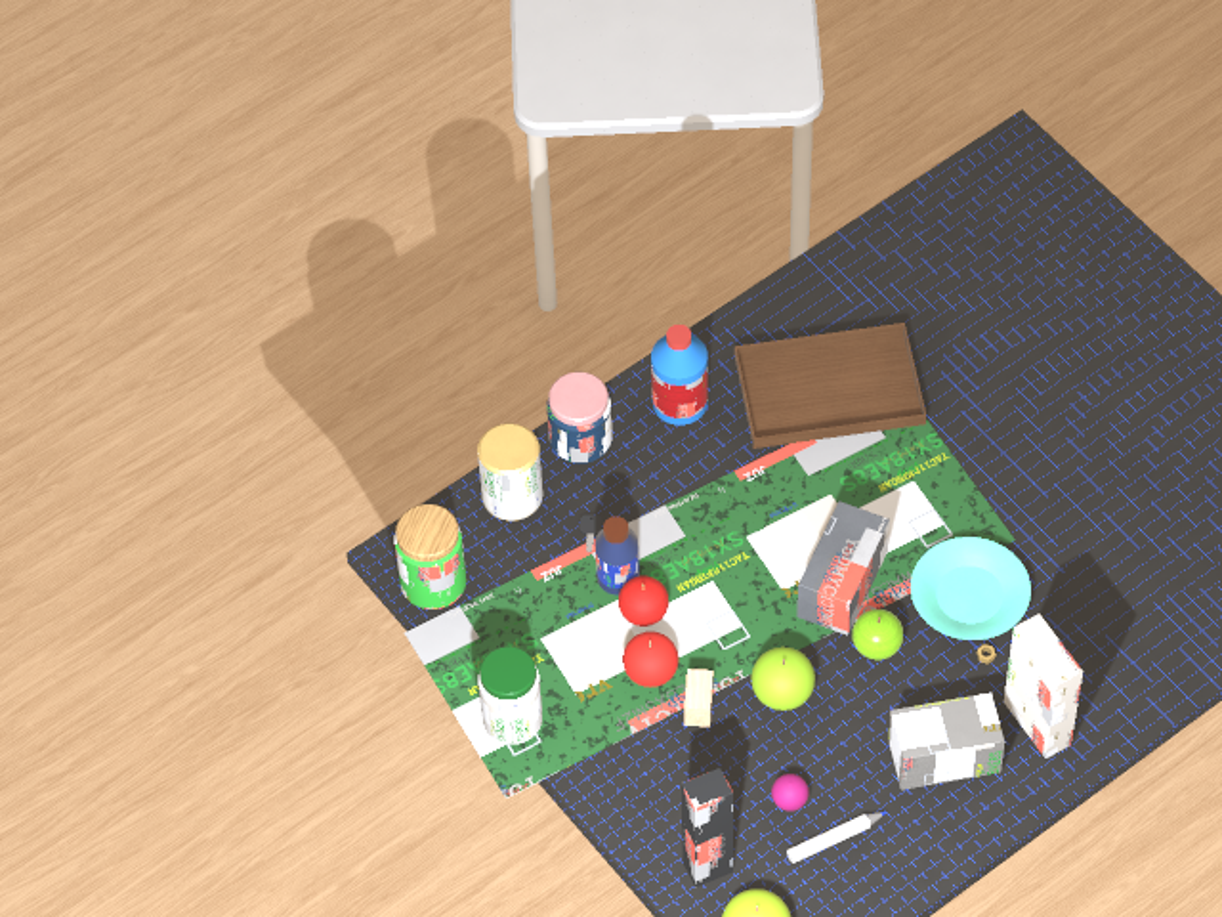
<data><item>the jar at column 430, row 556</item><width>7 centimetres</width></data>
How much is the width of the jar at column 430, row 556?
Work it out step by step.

Real size = 7.0 cm (given)
Answer: 7.0 cm
